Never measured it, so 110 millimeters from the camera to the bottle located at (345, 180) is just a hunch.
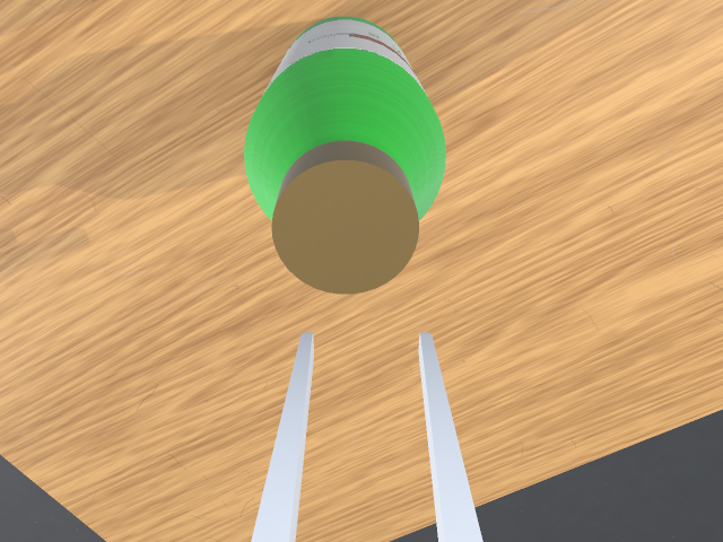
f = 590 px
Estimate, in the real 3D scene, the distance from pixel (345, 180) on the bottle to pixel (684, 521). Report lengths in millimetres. 2118 millimeters.
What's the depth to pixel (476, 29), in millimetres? 238 millimeters.
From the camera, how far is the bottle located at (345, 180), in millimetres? 115 millimeters.
